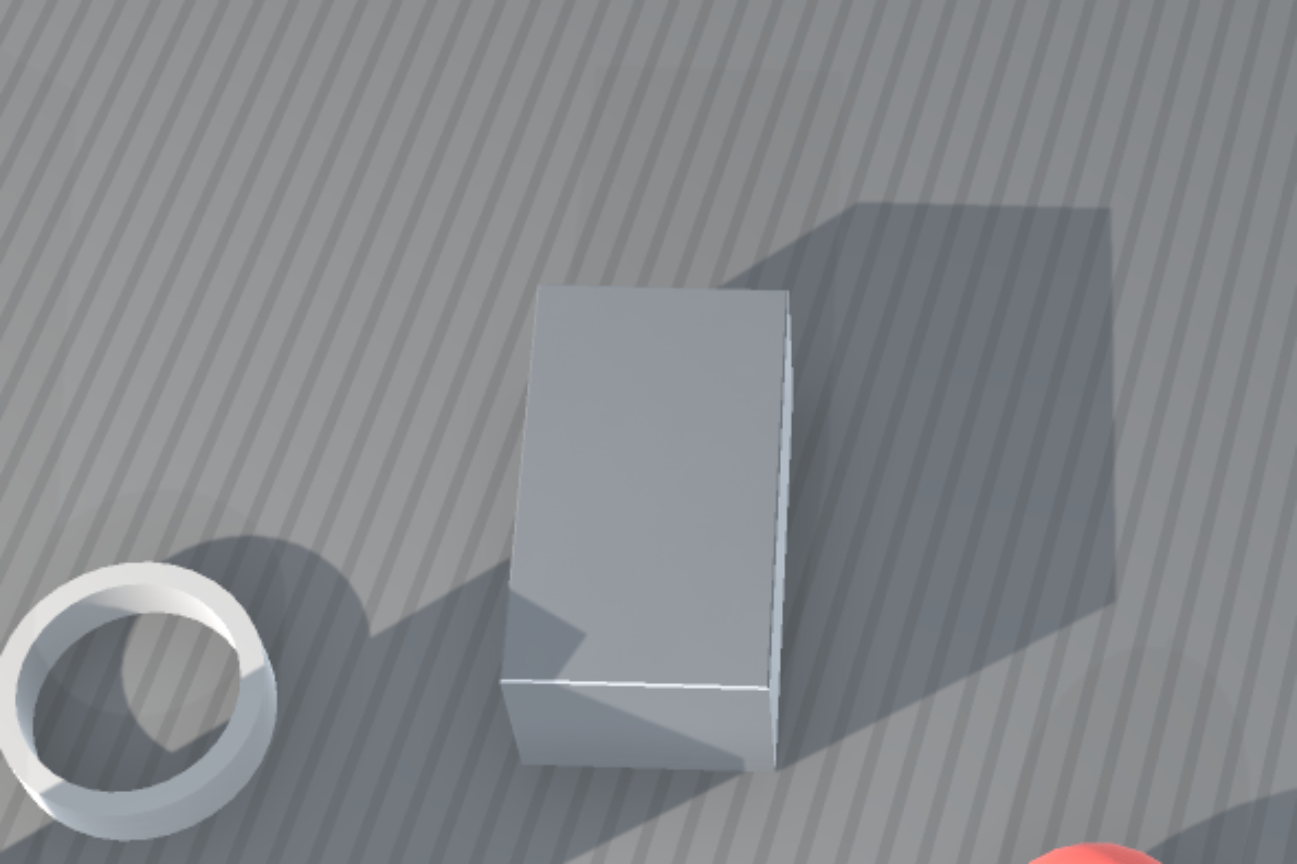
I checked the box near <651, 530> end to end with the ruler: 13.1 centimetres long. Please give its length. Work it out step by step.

Real size ≈ 13.1 cm (as stated)
So the length is 13.1 cm.
